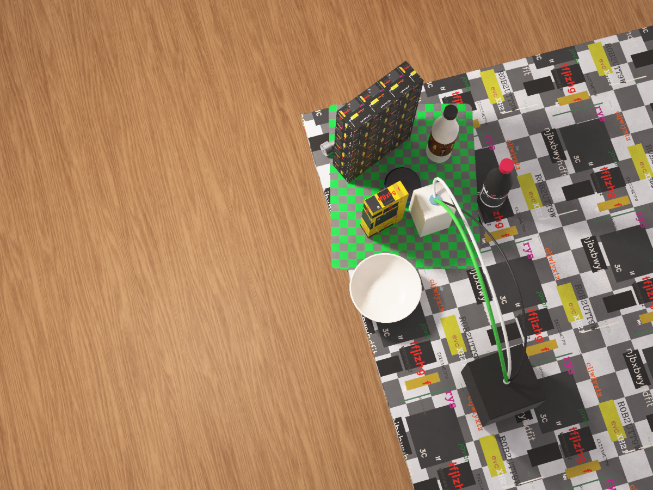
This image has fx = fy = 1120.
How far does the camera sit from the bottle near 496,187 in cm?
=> about 247 cm
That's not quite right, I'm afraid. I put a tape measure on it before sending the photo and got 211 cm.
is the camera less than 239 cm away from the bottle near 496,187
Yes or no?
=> yes
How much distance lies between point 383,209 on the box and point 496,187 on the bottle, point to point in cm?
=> about 22 cm
